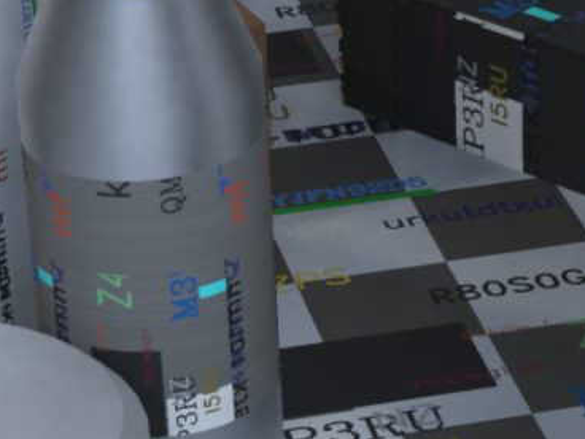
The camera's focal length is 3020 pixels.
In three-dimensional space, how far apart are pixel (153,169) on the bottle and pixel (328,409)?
0.079 m.
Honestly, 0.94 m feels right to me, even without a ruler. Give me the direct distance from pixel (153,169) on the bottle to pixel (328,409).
0.079 m.
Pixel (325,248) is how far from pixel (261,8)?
0.129 m.
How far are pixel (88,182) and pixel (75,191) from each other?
0.004 m.
